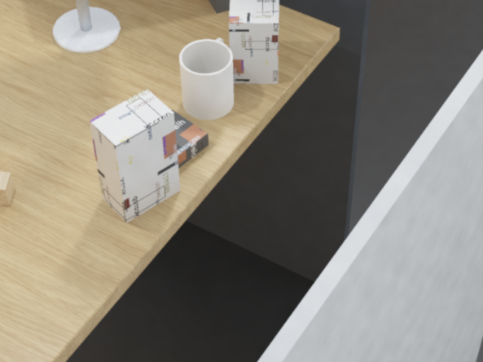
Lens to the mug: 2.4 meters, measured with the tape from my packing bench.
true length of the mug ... 0.17 meters
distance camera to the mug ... 2.4 meters
